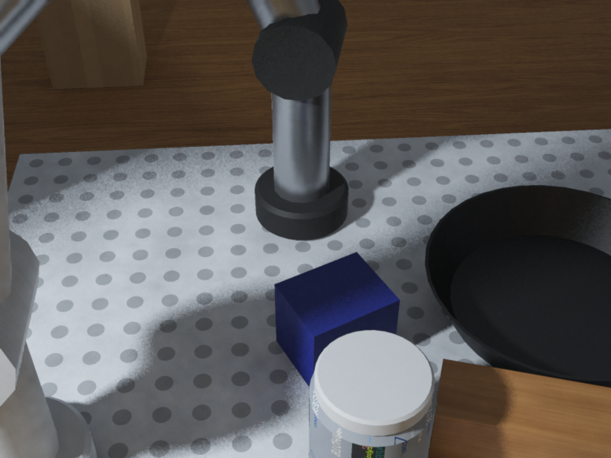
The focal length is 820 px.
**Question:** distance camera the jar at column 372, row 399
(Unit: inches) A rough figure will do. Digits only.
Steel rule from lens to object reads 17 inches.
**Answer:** 17

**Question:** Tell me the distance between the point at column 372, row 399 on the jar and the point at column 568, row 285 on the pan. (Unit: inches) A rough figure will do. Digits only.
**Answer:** 10

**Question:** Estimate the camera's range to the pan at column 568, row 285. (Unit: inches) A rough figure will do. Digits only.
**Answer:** 24

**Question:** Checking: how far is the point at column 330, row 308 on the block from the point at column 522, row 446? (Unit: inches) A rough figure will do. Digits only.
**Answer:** 6

